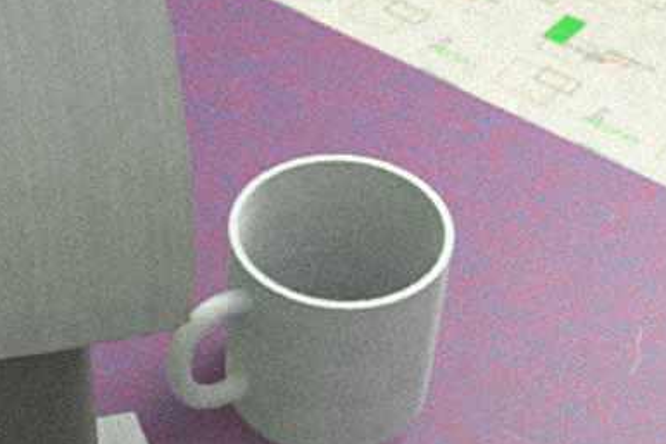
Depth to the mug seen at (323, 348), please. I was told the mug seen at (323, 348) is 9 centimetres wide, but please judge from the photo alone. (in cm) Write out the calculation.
Actual size ≈ 9.5 cm
Edges: (228, 258), (434, 346)
Size in pixels = sqrt((434 - 228)^2 + (346 - 258)^2) = 224 px
Focal length ≈ 1510 px
Distance = focal length * actual size / size in pixels = 1510 * 9.5 / 224 = 64.0 cm
